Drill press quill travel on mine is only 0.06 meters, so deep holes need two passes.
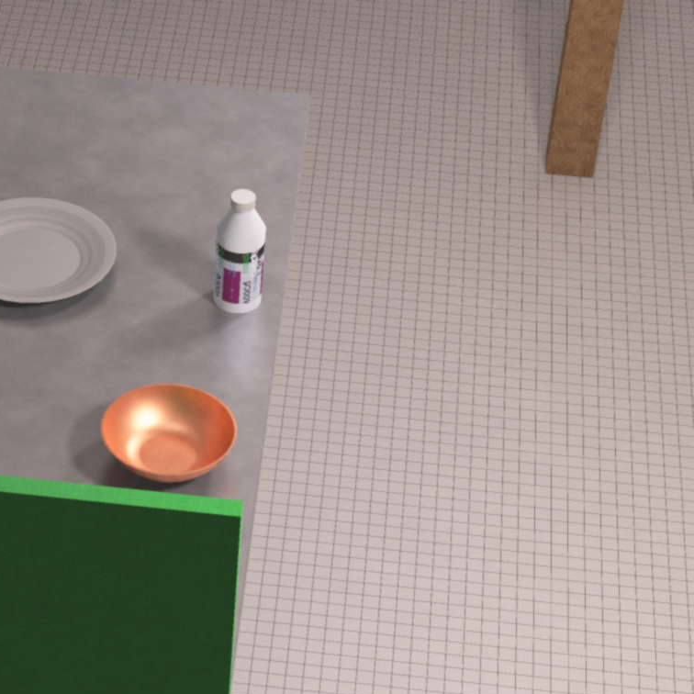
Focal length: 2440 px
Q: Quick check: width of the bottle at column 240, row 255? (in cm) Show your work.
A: Depth ≈ 301.2 cm
Edges: (215, 249), (263, 252)
Span in pixels = √((263 − 215)² + (252 − 249)²) = 48 px
Physical span = depth × span in pixels / focal length = 301.2 × 48 / 2440 = 5.9 cm
